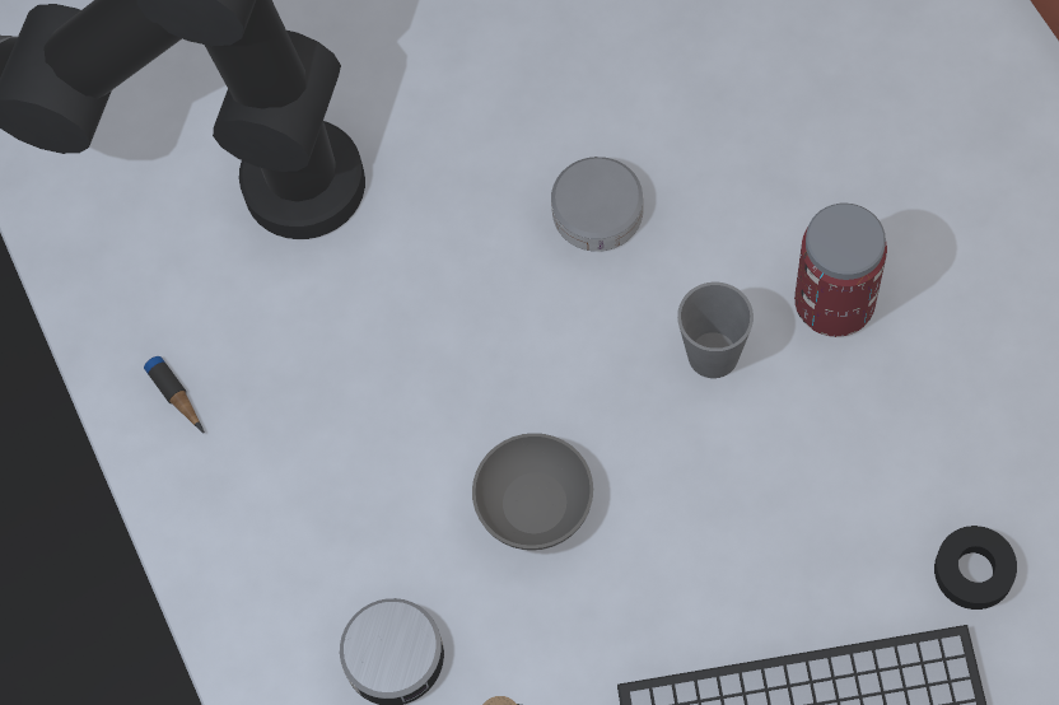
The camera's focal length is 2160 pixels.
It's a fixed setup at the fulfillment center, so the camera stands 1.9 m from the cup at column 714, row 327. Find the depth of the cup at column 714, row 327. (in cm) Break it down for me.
Distance = 190.0 cm (from the question)
Answer: 190.0 cm
